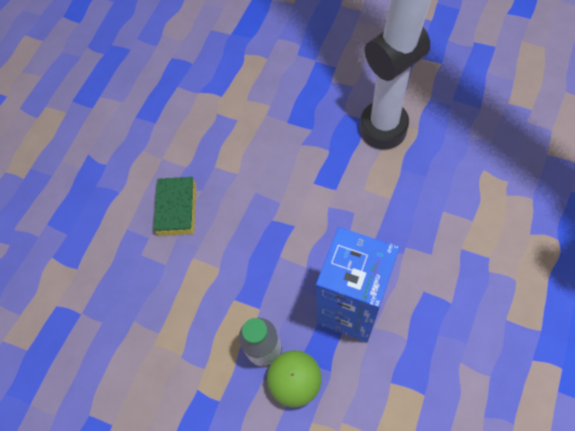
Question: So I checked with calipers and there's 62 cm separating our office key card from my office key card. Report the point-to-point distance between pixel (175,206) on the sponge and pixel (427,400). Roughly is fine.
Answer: From pixel (175,206) on the sponge to pixel (427,400) it is 46 cm.

